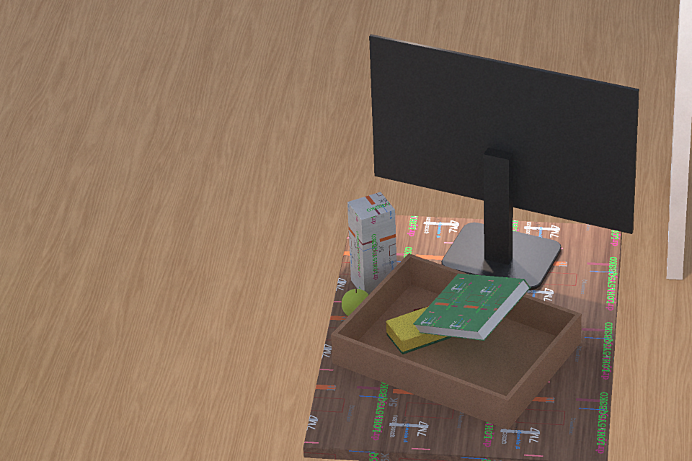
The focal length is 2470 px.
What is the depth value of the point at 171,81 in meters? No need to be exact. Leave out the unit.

7.3

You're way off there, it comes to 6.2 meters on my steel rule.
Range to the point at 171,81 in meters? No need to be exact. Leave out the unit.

6.2

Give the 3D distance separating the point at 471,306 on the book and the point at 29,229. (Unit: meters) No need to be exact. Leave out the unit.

1.9

